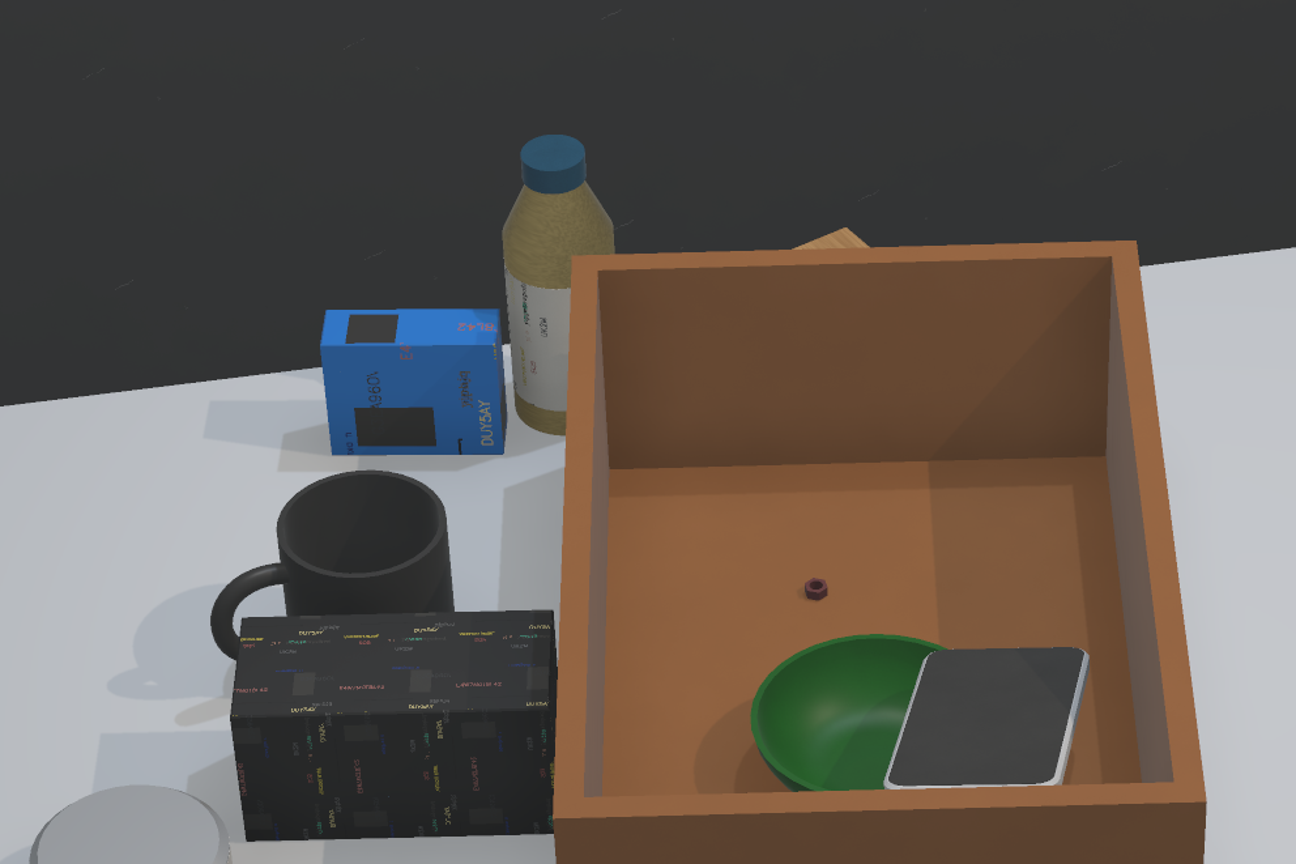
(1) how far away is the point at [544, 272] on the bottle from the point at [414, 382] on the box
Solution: 0.08 m
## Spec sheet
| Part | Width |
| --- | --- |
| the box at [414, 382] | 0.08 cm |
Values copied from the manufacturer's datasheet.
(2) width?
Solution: That 0.08 cm doesn't fit this picture. I'd estimate 0.08 m.
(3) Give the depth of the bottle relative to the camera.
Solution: 2.16 m
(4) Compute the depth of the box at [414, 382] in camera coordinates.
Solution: 2.18 m
